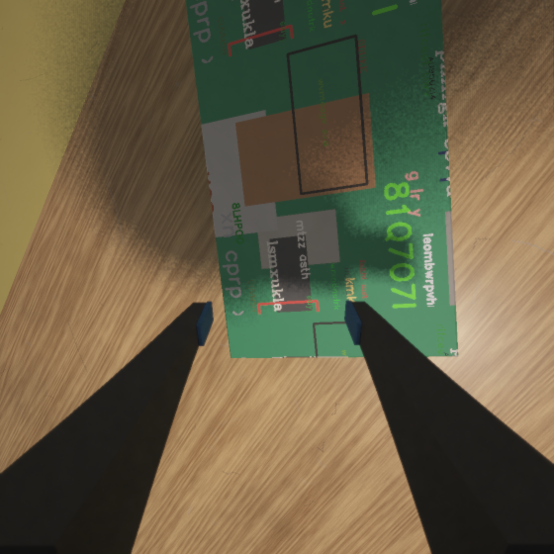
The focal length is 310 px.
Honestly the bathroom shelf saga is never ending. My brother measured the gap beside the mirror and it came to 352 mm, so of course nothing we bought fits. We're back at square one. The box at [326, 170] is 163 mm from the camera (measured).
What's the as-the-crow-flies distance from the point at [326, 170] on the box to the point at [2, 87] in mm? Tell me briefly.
284 mm

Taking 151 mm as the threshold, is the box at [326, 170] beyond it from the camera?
yep

